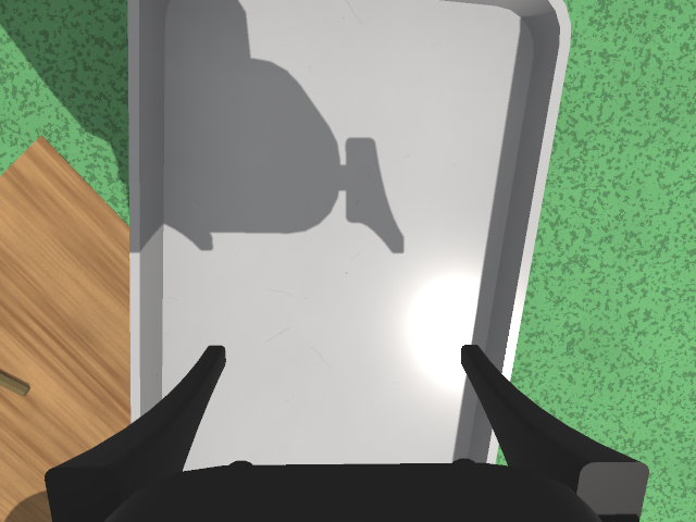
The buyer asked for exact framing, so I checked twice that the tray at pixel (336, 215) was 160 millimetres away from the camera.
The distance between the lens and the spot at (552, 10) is 130 millimetres.
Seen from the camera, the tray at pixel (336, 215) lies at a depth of 160 millimetres.
